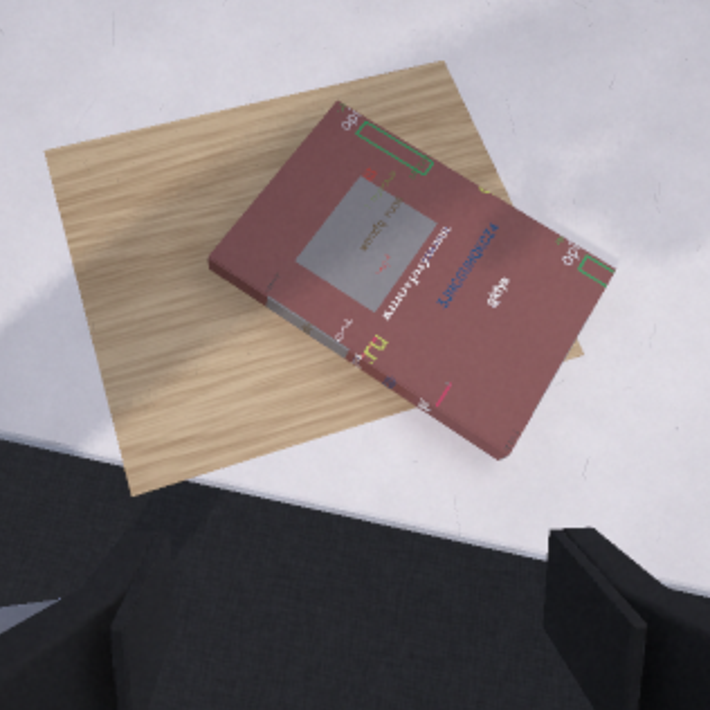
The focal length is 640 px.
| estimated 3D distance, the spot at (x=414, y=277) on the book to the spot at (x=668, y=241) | 18.4 cm |
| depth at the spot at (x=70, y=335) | 36.8 cm |
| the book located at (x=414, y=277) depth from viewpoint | 39.8 cm |
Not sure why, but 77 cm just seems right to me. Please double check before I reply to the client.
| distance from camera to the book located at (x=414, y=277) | 39.8 cm |
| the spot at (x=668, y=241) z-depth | 45.6 cm |
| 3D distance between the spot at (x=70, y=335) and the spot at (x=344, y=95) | 25 cm |
